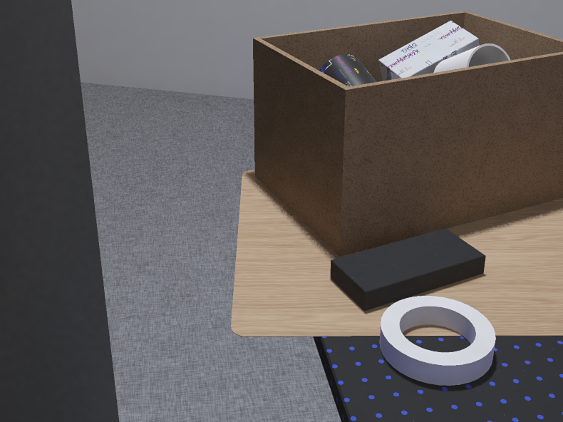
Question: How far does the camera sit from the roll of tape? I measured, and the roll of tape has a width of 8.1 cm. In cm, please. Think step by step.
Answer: Actual size = 8.1 cm, as given
Edges: (380, 332), (494, 348)
Size in pixels = sqrt((494 - 380)^2 + (348 - 332)^2) = 115 px
Focal length: about 730 px
Depth = focal length * actual size / size in pixels = 730 * 8.1 / 115 = 51.4 cm
